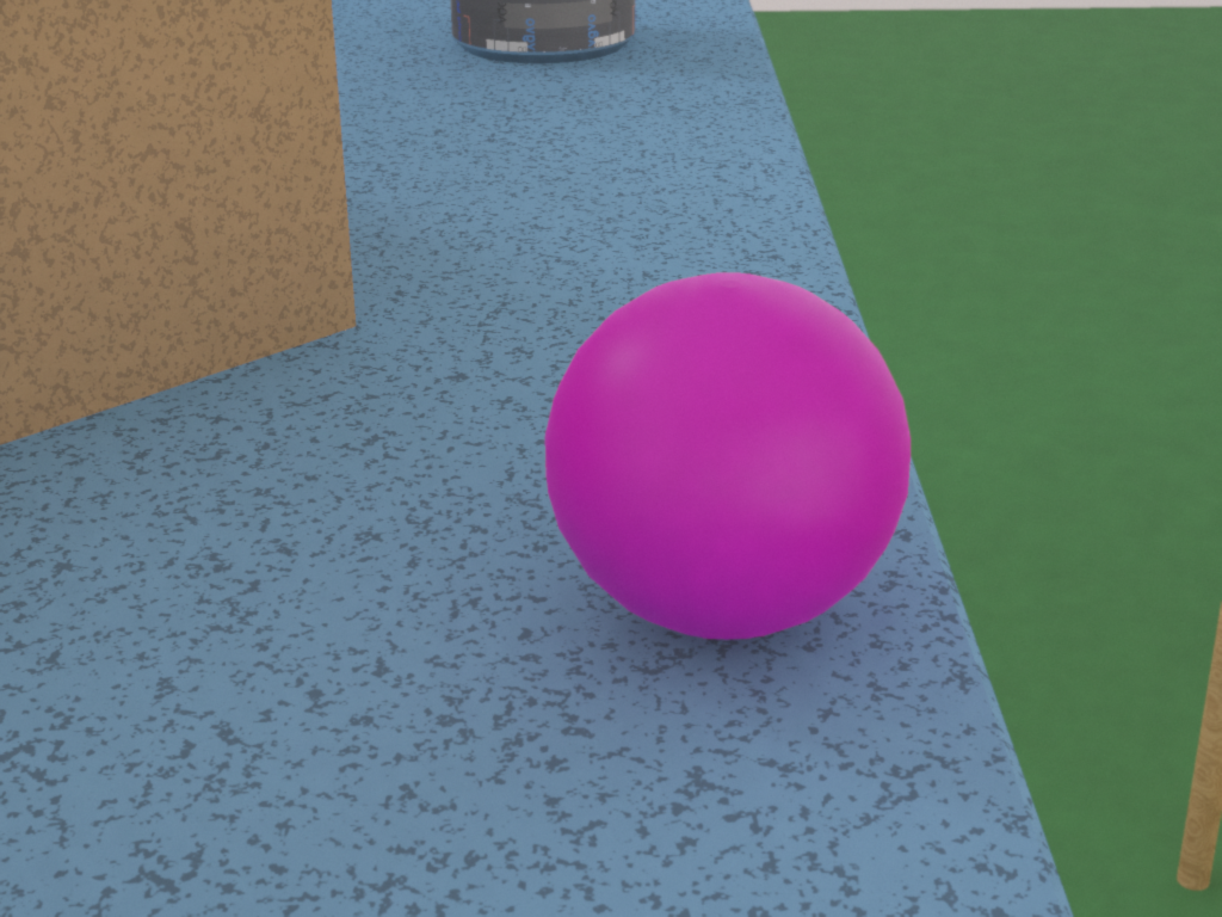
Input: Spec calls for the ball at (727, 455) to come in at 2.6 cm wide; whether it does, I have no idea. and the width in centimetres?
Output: About 5.5 cm.
